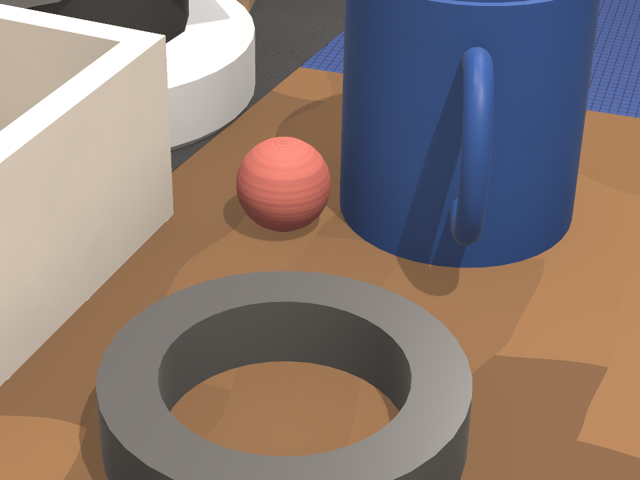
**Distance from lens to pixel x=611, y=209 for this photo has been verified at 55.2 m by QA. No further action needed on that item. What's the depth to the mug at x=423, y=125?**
About 48.7 cm.

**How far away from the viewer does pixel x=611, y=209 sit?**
It looks closer to 55.2 cm, so I'd double-check that 55.2 m.

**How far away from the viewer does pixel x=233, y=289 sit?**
It's 45.7 cm away.

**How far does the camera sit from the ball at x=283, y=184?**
51 cm, roughly.

